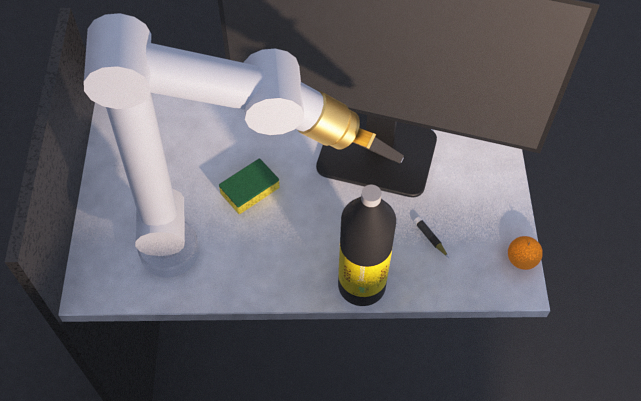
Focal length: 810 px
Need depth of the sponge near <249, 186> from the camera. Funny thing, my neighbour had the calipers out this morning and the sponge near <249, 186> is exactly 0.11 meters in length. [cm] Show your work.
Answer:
True size = 11.0 cm, as given
Opposite edges: (227, 200), (271, 171)
Size in the image = sqrt((271 - 227)**2 + (200 - 171)**2) = 53 px
Depth = focal length * true size / size in the image = 810 * 11.0 / 53 = 168.1 cm
